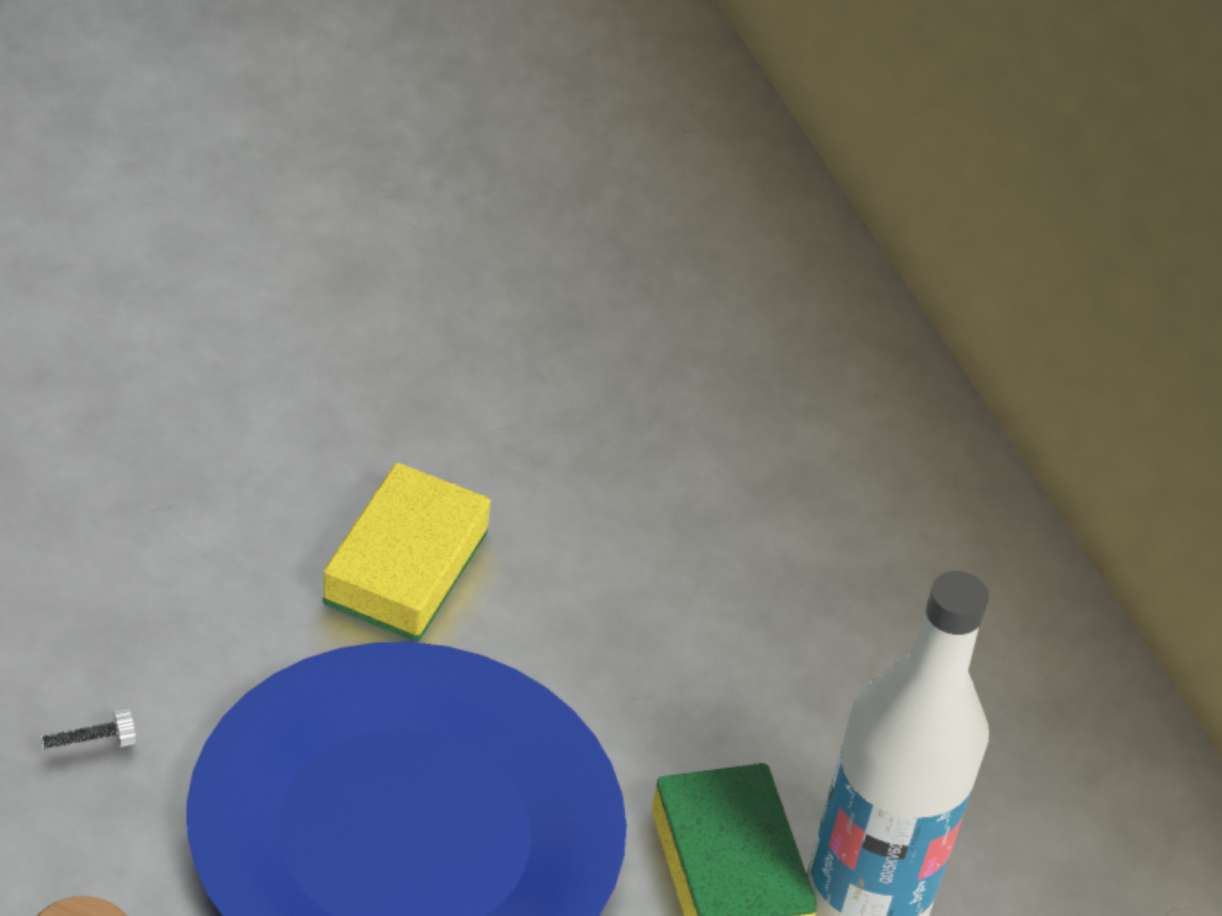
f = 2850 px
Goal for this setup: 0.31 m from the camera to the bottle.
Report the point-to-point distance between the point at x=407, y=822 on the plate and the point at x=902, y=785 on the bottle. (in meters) 0.33
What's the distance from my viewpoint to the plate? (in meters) 1.76
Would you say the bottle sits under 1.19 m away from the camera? No
